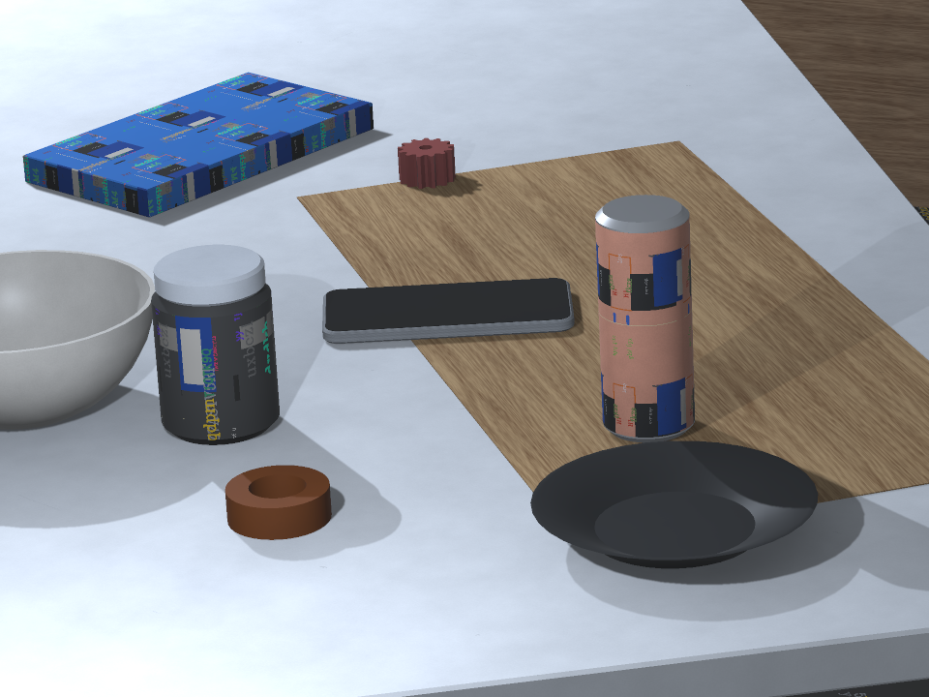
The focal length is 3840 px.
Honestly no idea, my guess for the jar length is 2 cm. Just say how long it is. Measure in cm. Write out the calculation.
Distance ≈ 221.9 cm
Edges: (207, 245), (221, 444)
Span in the image = sqrt((221 - 207)^2 + (444 - 245)^2) = 199 px
Actual span = distance * span in the image / focal length = 221.9 * 199 / 3840 = 11.5 cm
